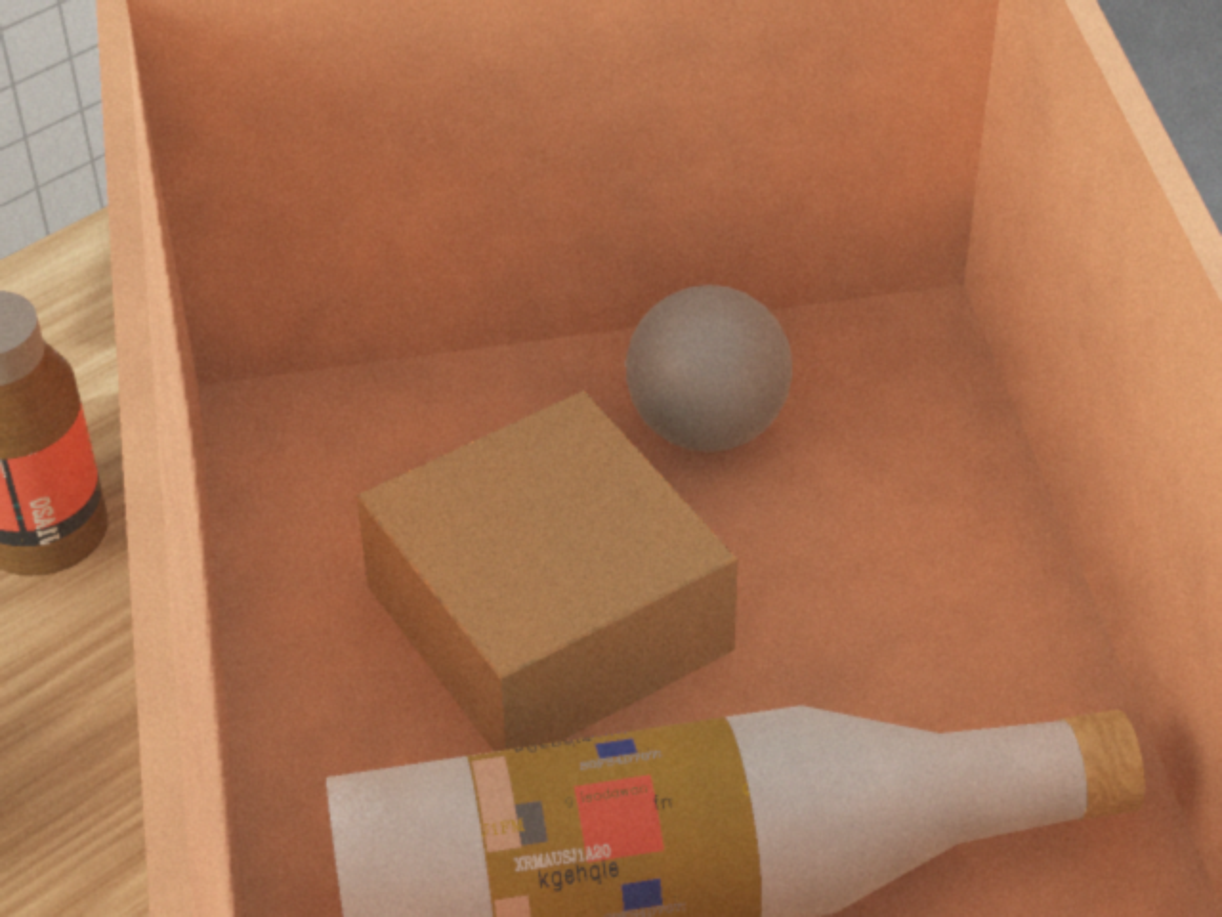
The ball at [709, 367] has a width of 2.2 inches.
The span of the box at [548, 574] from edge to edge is 3.9 inches.
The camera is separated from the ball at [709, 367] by 32.4 inches.
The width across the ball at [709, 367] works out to 2.2 inches.
